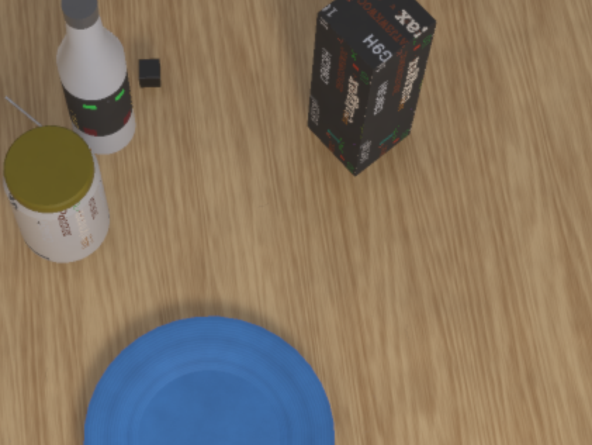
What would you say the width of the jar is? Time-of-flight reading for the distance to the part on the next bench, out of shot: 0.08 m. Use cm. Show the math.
Distance: about 129.5 cm
Opposite edges: (11, 205), (101, 182)
Size in pixels = sqrt((101 - 11)^2 + (205 - 182)^2) = 93 px
Focal length: about 1500 px
True size = distance * size in pixels / focal length = 129.5 * 93 / 1500 = 8.0 cm
